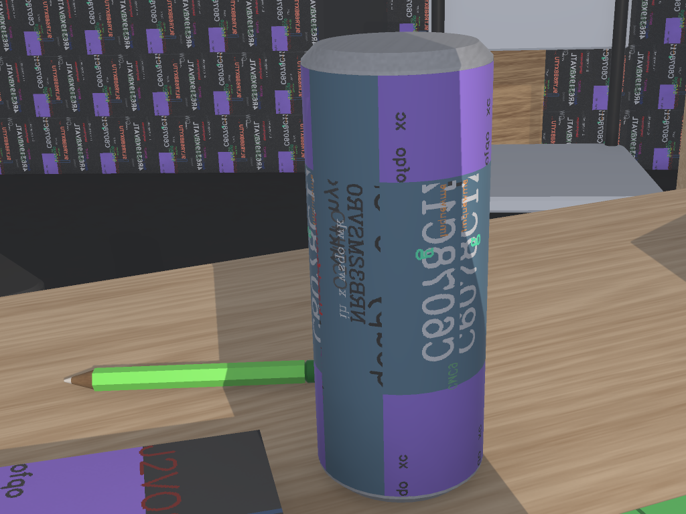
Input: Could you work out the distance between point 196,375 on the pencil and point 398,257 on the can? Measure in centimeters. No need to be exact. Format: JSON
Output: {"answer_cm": 13}
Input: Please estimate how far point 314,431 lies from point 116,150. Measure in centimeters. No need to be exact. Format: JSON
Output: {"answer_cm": 351}
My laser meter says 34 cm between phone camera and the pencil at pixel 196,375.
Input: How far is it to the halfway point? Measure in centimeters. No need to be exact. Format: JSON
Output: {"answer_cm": 17}
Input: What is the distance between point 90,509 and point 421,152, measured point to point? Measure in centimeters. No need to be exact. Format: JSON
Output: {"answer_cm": 13}
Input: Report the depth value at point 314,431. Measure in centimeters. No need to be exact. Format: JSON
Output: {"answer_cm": 31}
